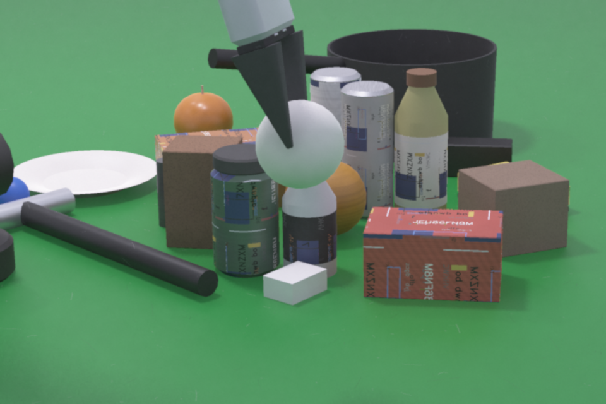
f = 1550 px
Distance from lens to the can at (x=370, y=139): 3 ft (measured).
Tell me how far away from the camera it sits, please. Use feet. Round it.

3 ft

